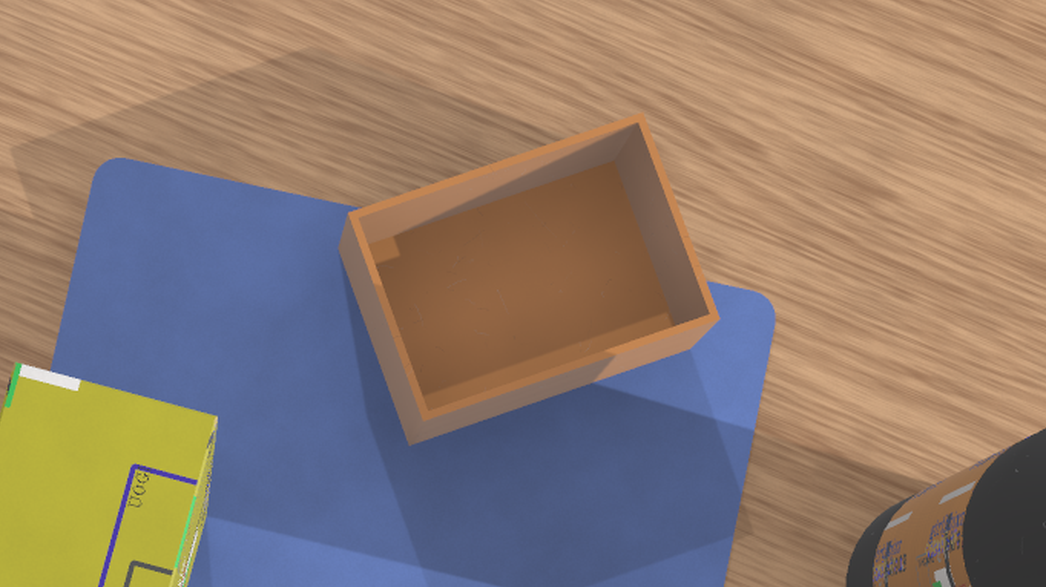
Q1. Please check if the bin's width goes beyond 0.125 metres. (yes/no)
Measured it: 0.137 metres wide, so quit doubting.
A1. yes

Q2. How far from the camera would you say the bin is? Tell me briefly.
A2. 1.178 metres from the camera.

